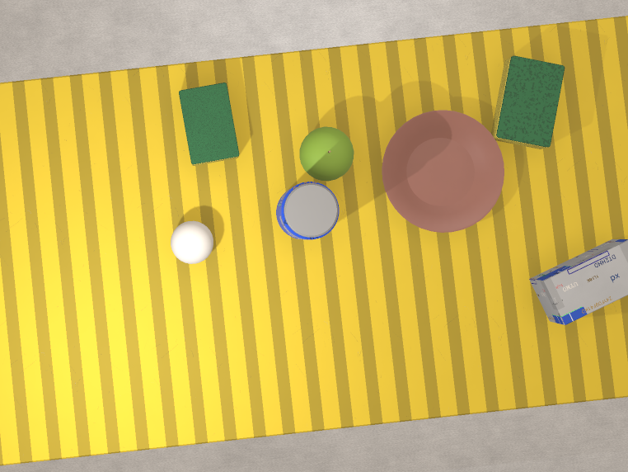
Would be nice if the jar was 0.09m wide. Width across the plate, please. Around 0.16m across.
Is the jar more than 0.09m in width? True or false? False.
